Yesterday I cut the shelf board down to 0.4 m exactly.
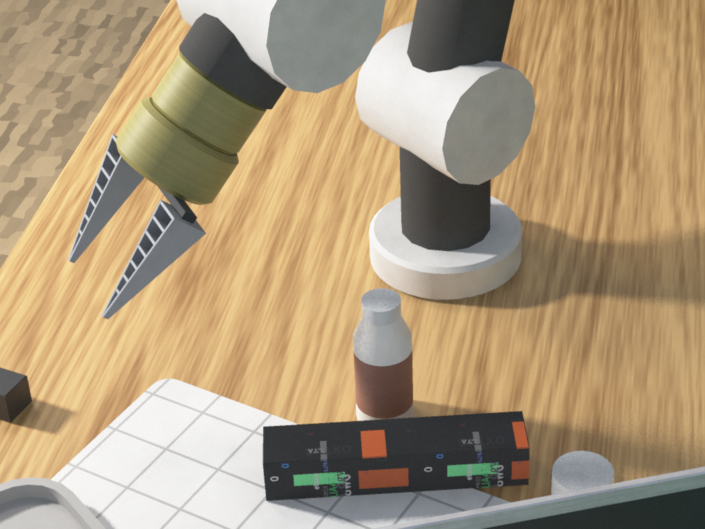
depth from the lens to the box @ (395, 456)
about 1.17 m
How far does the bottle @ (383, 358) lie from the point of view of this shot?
about 1.208 m
